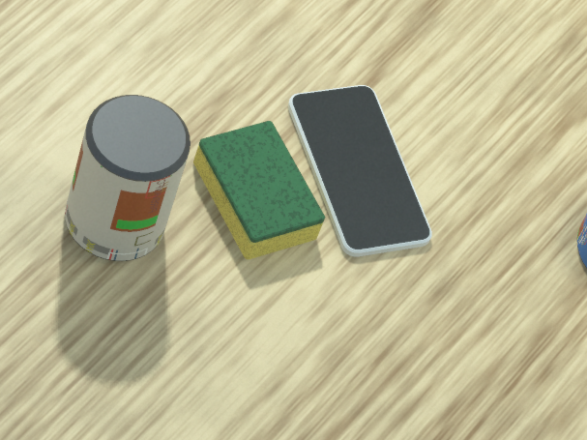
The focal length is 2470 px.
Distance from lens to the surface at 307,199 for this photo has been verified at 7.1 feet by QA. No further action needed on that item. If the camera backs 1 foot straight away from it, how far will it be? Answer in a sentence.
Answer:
That would be 8.1 feet.
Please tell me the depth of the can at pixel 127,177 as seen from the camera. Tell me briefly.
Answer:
Depth: 6.6 feet.
